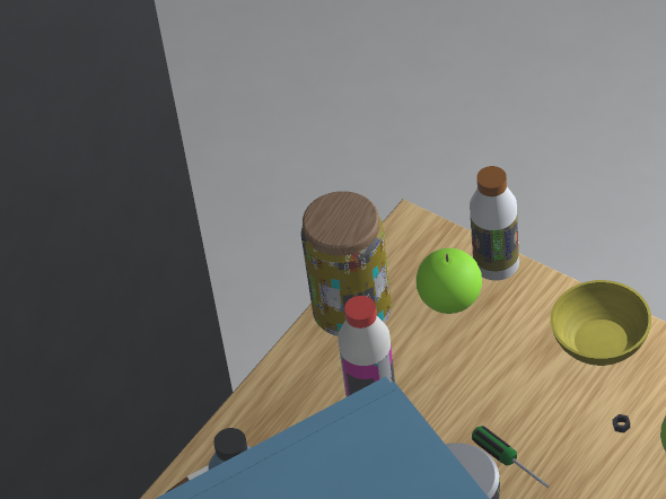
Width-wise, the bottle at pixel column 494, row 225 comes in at 5 cm.
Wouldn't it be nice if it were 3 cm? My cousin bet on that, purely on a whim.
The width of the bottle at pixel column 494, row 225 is 5 cm.
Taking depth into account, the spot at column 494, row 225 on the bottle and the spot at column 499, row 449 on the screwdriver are 24 cm apart.
